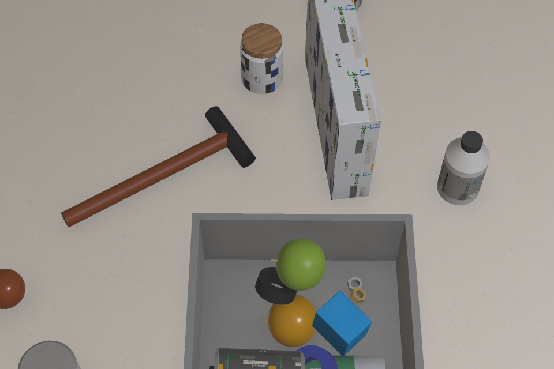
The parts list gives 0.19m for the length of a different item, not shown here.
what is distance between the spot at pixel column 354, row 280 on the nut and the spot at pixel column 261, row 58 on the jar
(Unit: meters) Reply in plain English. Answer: About 0.37m apart.
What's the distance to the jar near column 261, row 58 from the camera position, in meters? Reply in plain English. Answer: About 1.54m from the camera.
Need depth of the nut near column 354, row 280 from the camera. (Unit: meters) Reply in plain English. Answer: The nut near column 354, row 280 sits about 1.43m away.
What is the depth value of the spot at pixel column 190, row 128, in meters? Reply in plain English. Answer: The spot at pixel column 190, row 128 sits about 1.58m away.
